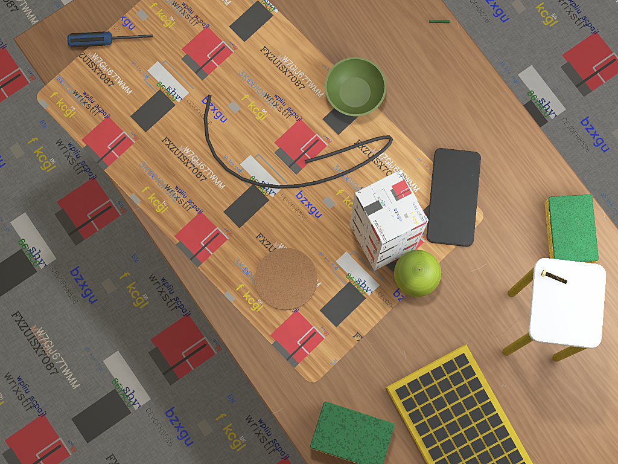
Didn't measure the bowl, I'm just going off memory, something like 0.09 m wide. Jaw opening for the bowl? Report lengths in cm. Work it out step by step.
Depth ≈ 178.9 cm
Edges: (334, 65), (377, 107)
Apparent span = √((377 - 334)² + (107 - 65)²) = 60 px
Focal length ≈ 1220 px
Actual span = depth × apparent span / focal length = 178.9 × 60 / 1220 = 8.8 cm
